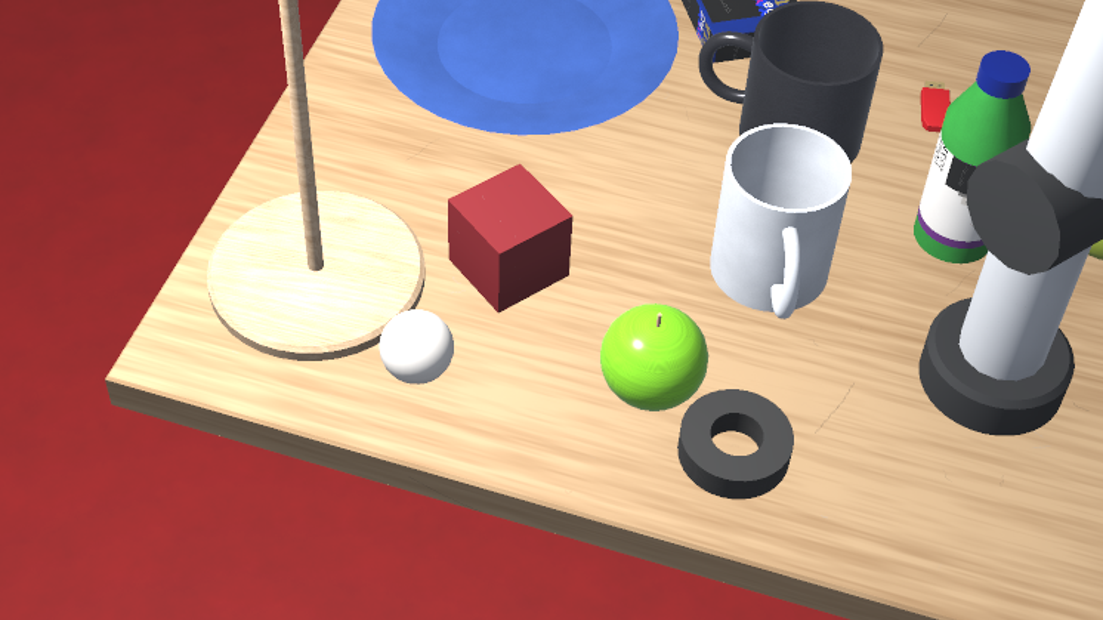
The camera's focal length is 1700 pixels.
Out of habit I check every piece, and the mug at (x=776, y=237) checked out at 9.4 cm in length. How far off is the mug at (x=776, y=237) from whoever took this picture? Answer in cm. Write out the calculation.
Physical size = 9.4 cm (your figure)
Opposite edges: (755, 308), (798, 126)
Size in the image = sqrt((798 - 755)^2 + (308 - 126)^2) = 187 px
Depth = focal length * physical size / size in the image = 1700 * 9.4 / 187 = 85.5 cm
